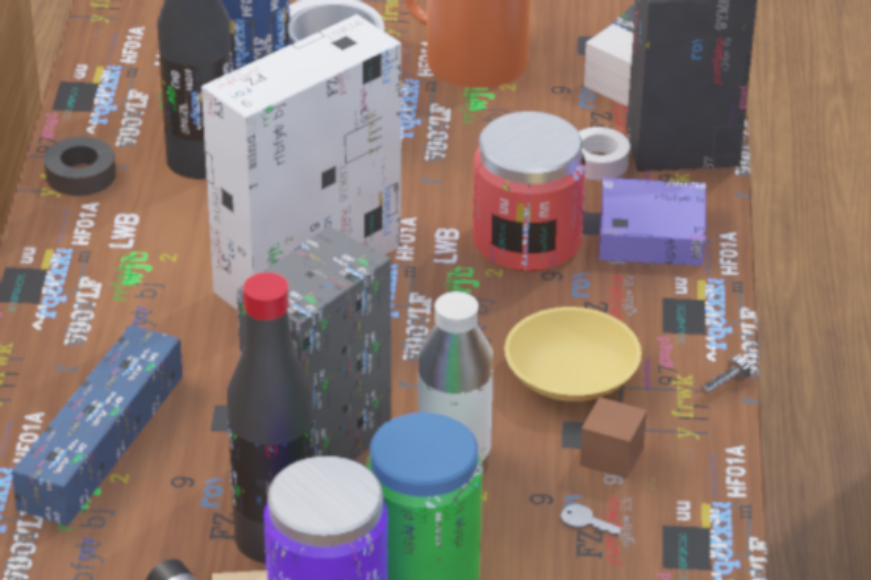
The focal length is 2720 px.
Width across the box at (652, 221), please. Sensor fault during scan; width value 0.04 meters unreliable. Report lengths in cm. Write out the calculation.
Distance: about 222.5 cm
Edge pixels: (602, 219), (703, 224)
Size in the image = sqrt((703 - 602)^2 + (224 - 219)^2) = 101 px
Real size = distance * size in the image / focal length = 222.5 * 101 / 2720 = 8.3 cm
